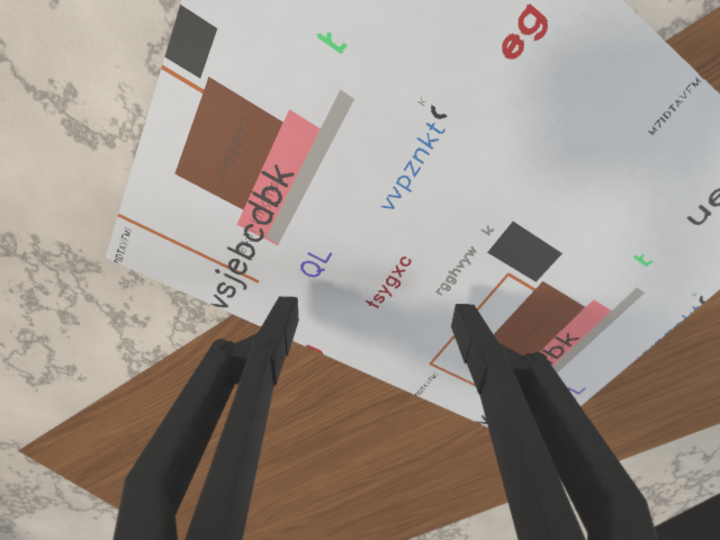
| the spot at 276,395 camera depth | 21 centimetres. |
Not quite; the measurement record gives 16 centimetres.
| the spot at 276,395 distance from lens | 16 centimetres. |
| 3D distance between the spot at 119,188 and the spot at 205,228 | 3 centimetres. |
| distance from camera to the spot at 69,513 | 20 centimetres. |
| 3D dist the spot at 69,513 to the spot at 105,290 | 17 centimetres. |
